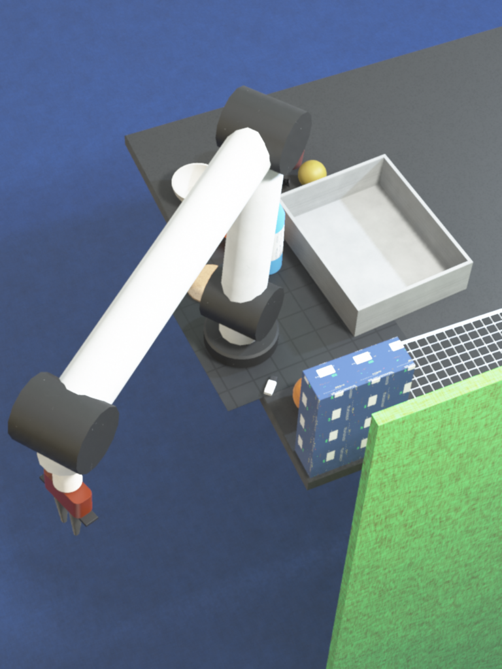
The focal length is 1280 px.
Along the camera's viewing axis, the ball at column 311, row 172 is 2.53 m out.
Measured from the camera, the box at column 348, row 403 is 2.03 m away.
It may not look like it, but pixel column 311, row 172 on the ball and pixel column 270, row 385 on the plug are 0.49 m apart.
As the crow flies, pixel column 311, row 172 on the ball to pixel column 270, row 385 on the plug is 0.49 m.
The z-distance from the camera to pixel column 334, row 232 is 2.51 m.
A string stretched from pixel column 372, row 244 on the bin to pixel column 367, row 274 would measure 0.07 m.
